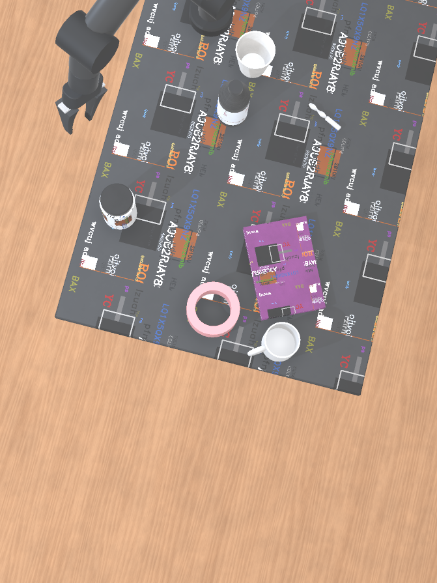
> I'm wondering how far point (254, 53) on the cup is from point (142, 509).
1.3 m.
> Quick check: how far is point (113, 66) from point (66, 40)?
1.4 m.
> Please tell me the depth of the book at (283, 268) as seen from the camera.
2.2 m.
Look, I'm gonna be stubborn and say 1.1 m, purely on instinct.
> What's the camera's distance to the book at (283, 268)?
2.2 m.
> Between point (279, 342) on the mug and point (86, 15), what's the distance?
0.8 m.
